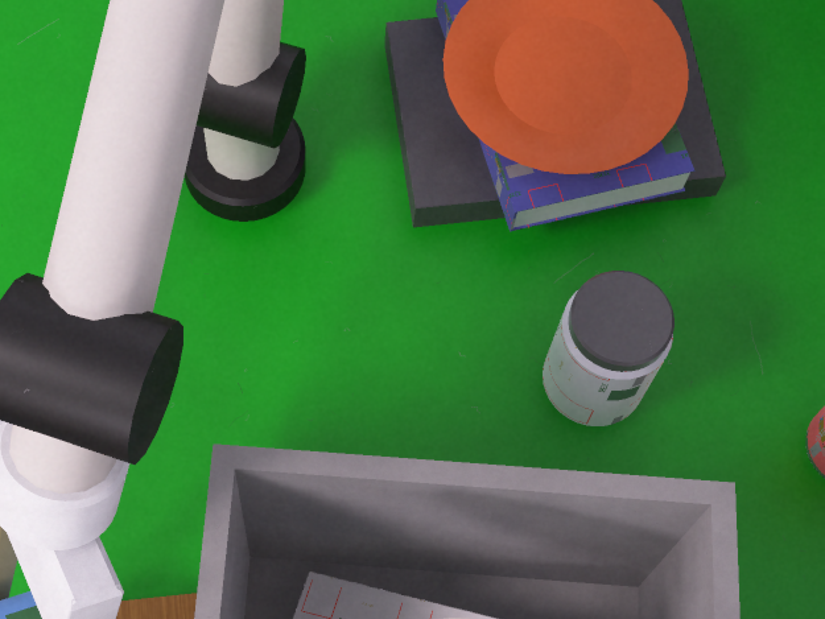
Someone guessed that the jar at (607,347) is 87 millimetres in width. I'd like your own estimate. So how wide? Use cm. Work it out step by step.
Distance ≈ 102.9 cm
Endpoints: (559, 323), (657, 372)
Apparent size = √((657 - 559)² + (372 - 323)²) = 110 px
Focal length ≈ 1530 px
Physical size = distance × apparent size / focal length = 102.9 × 110 / 1530 = 7.4 cm
